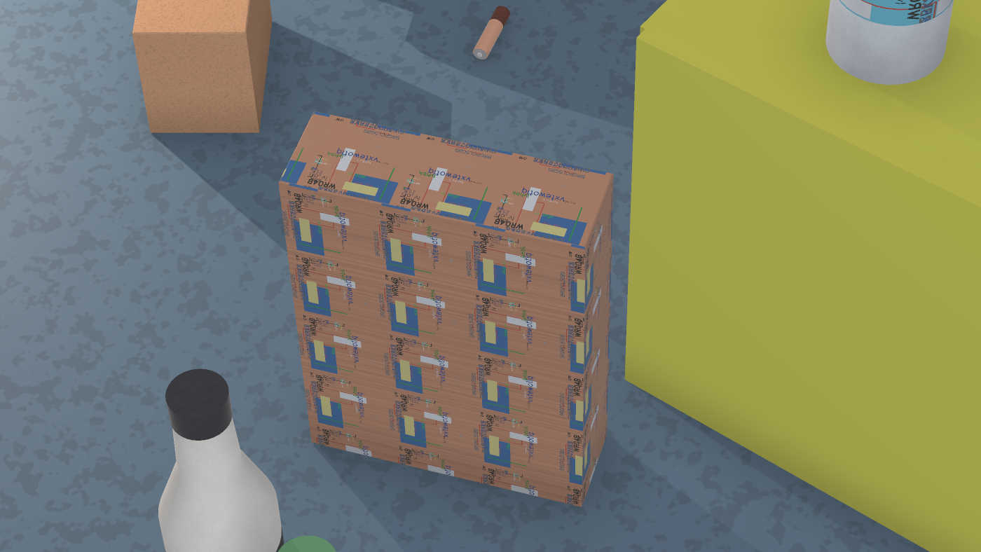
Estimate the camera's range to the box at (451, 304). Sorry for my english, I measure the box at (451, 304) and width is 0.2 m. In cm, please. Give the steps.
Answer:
Actual size ~ 20.0 cm (as stated)
Opposite edges: (290, 276), (609, 342)
Size in the image = sqrt((609 - 290)**2 + (342 - 276)**2) = 326 px
Focal length ~ 2420 px
Depth = focal length * actual size / size in the image = 2420 * 20.0 / 326 = 148.5 cm
